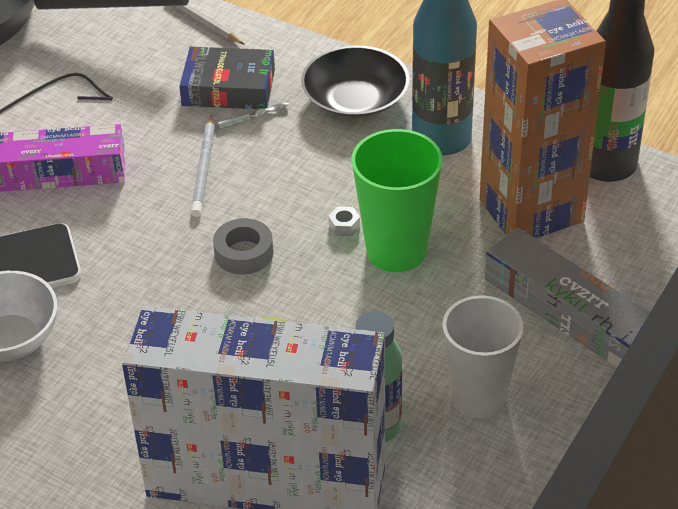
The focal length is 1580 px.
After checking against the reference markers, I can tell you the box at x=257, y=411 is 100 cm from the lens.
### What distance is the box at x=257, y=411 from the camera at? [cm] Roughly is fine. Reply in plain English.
The range from the camera to the box at x=257, y=411 is 100 cm.

